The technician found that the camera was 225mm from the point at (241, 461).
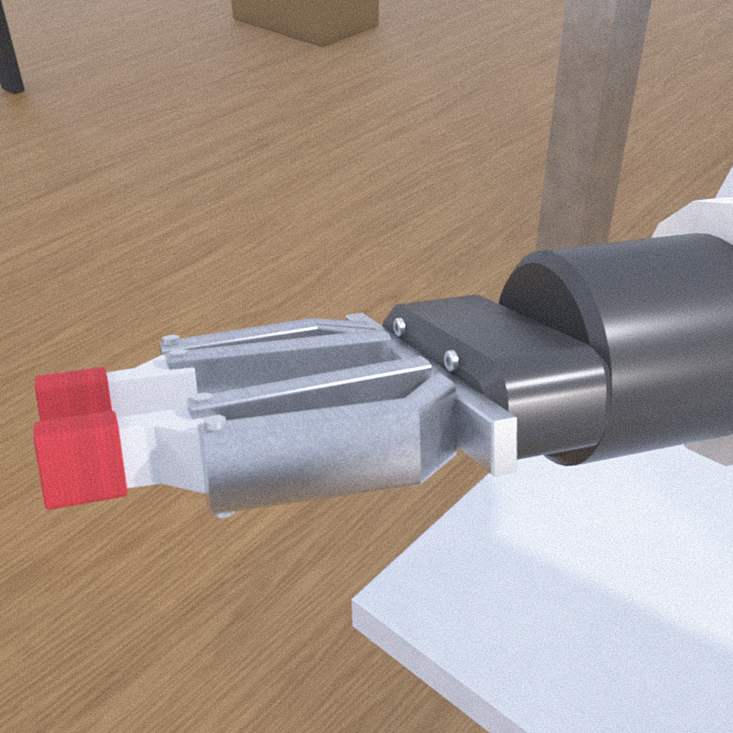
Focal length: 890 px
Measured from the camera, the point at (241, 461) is 225mm away.
